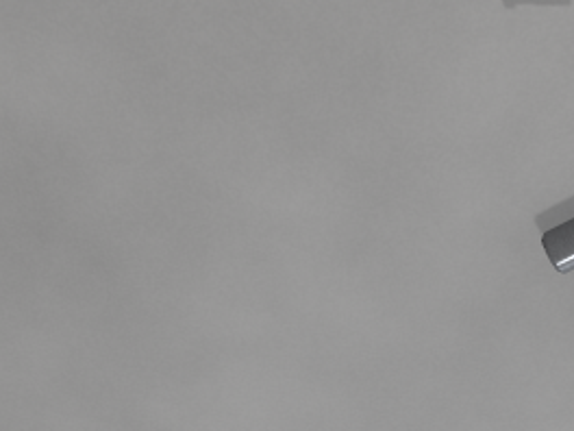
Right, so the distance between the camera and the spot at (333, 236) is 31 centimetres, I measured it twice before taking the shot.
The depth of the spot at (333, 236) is 31 centimetres.
